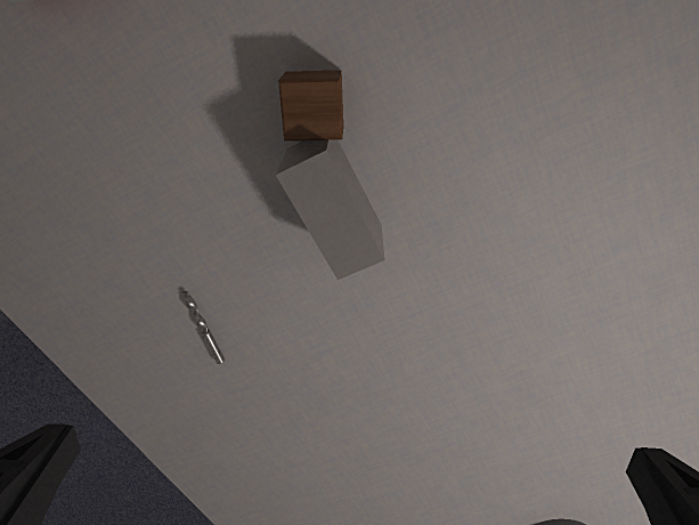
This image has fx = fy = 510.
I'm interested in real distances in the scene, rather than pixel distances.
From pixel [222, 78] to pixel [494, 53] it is 16.8 cm.
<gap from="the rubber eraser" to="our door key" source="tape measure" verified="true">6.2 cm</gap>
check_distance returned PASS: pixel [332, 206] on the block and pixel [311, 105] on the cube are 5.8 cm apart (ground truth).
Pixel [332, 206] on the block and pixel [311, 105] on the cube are 5.8 cm apart.
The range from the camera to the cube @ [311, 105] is 28.9 cm.
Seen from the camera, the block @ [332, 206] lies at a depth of 30 cm.
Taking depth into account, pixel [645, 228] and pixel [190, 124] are 32.1 cm apart.
